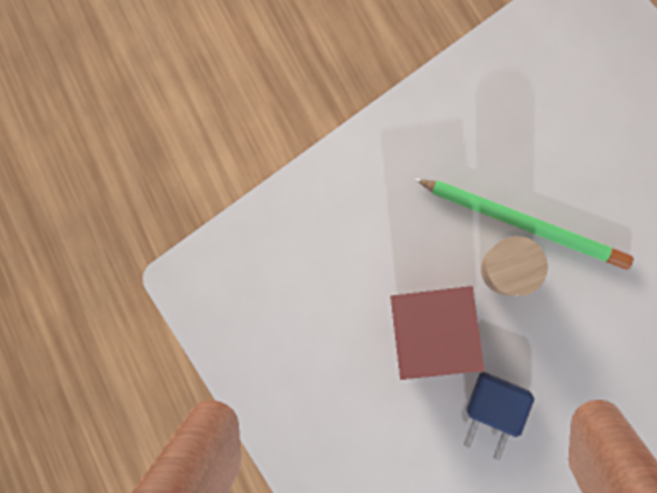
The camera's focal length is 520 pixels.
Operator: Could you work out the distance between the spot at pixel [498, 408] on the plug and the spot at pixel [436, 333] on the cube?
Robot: 66 mm.
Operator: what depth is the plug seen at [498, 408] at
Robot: 302 mm.
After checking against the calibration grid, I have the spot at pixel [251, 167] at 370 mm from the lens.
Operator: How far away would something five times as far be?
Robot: 1850 mm.
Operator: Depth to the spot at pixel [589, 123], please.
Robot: 322 mm.
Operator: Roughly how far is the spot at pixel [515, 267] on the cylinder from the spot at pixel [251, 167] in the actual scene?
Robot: 192 mm.
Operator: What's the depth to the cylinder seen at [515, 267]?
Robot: 280 mm.
